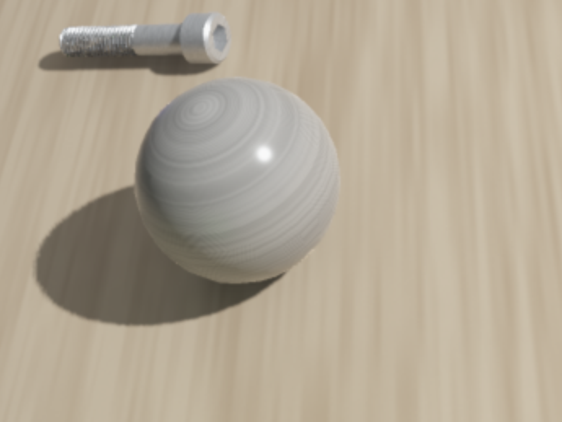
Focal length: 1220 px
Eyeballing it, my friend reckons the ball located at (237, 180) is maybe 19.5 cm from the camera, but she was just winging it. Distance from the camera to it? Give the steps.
True size ≈ 3.8 cm
Edges: (136, 180), (339, 180)
Size in pixels = 339 − 136 = 203 px
Depth = focal length × true size / size in pixels = 1220 × 3.8 / 203 = 22.8 cm
